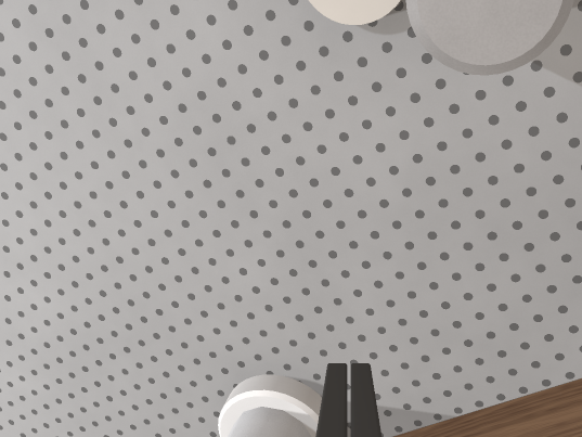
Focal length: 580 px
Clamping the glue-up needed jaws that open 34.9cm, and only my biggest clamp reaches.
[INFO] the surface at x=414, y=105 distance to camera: 32.9cm
